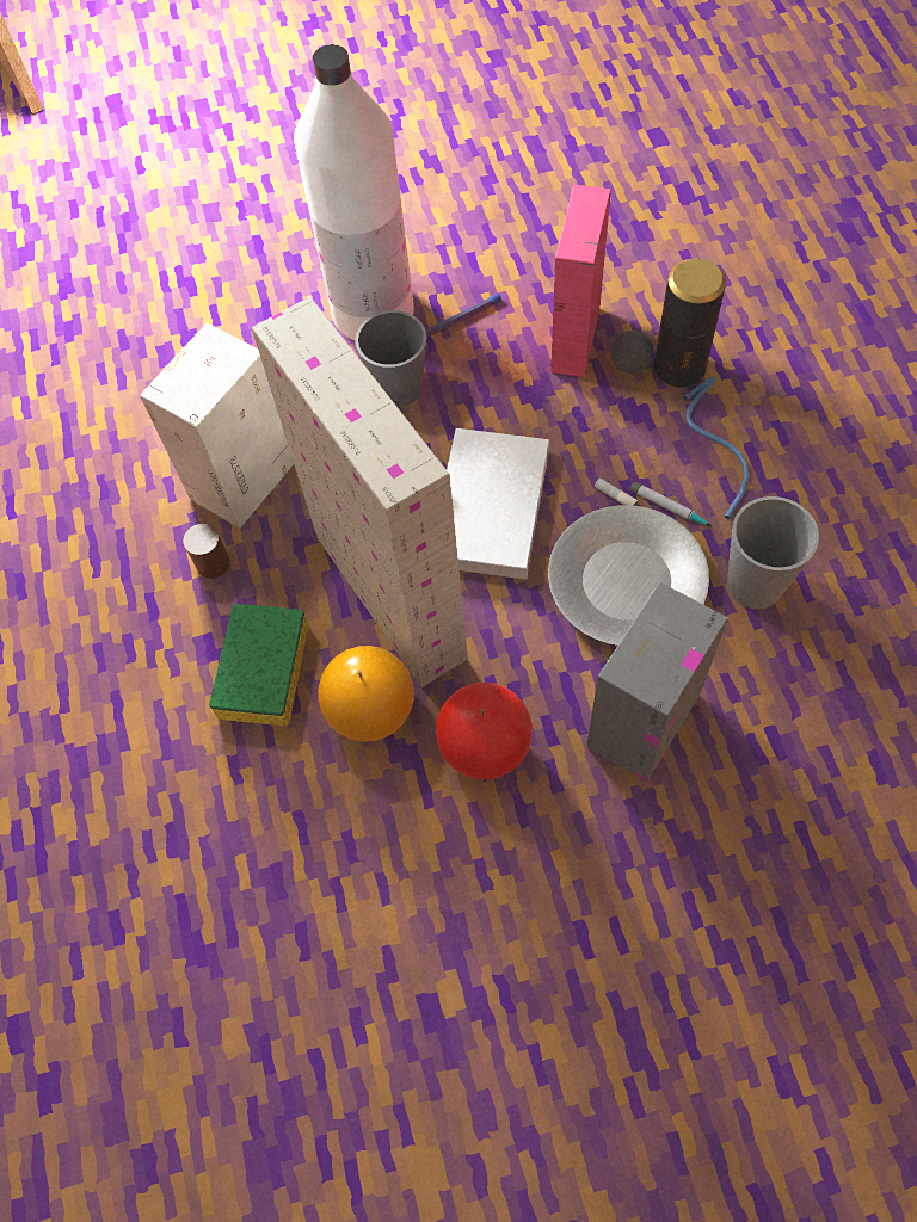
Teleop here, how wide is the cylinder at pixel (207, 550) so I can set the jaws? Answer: 1.3 inches
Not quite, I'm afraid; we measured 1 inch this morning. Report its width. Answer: 1 inch
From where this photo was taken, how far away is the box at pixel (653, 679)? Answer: 26.5 inches
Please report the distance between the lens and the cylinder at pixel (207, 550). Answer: 32.5 inches
